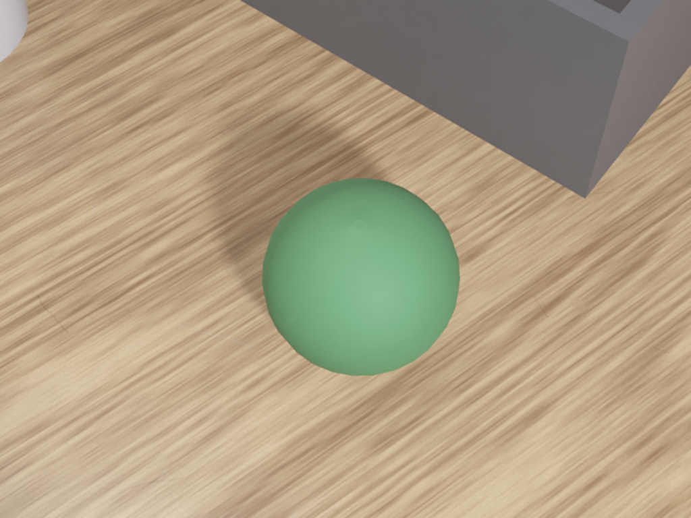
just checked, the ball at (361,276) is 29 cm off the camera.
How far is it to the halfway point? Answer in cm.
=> 14.5 cm.
